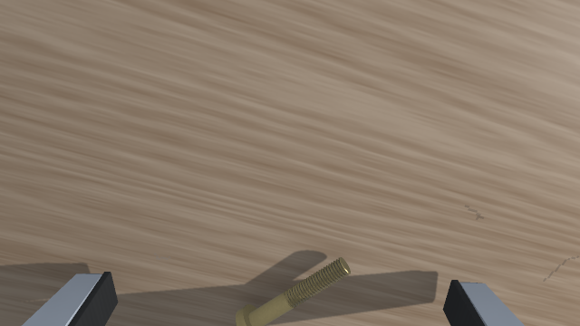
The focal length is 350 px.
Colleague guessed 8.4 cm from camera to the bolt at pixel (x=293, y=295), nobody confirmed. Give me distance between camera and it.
11.1 cm.
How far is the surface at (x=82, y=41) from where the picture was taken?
8.9 cm.
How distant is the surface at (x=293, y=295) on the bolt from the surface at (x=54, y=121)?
8.6 cm.
